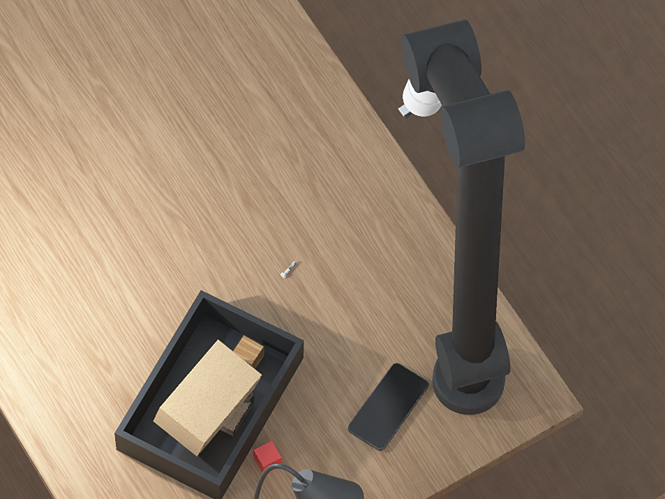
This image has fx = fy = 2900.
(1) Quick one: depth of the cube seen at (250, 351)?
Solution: roughly 16.2ft
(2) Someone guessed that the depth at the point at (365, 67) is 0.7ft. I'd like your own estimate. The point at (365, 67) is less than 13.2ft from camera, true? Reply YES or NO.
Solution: NO
